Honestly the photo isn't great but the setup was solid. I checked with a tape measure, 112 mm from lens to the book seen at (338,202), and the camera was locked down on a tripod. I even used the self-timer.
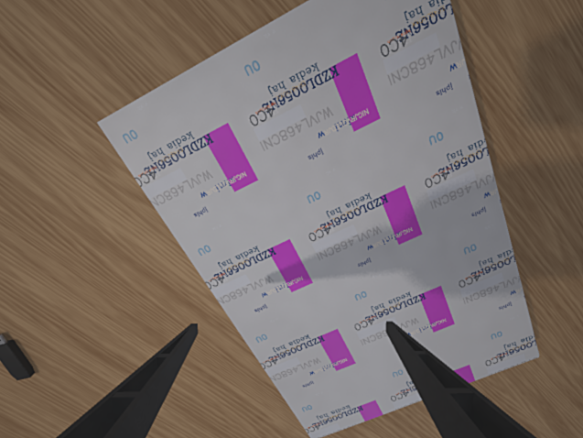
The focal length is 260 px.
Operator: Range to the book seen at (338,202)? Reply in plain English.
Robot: The depth of the book seen at (338,202) is 112 mm.
